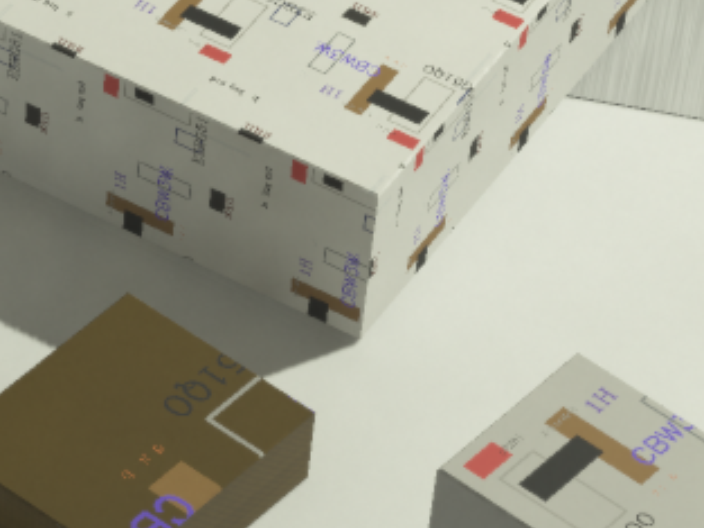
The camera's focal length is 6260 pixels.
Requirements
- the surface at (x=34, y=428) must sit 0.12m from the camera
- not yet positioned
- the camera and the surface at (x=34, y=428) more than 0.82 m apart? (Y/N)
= Y
